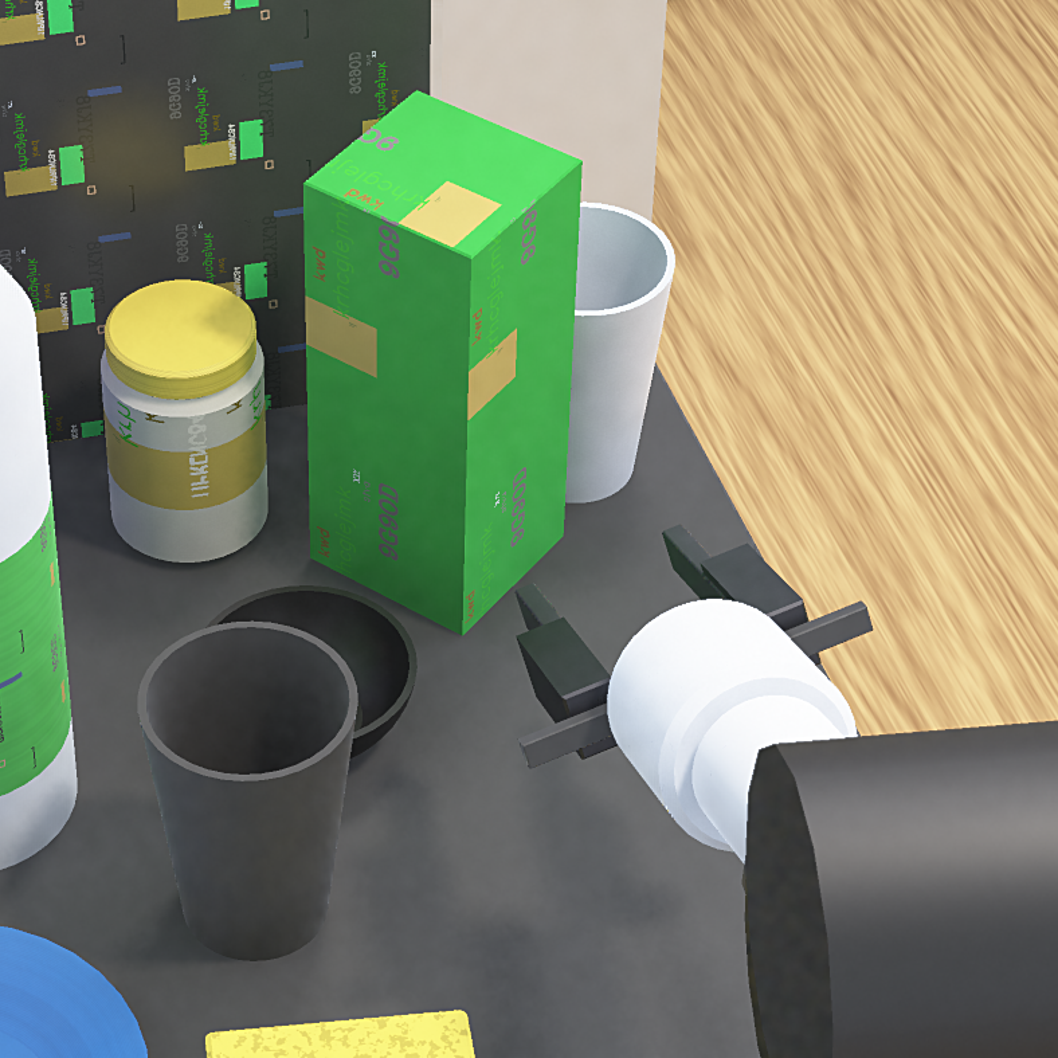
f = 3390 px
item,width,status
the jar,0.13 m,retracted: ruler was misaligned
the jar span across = 0.06 m
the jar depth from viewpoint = 1.34 m
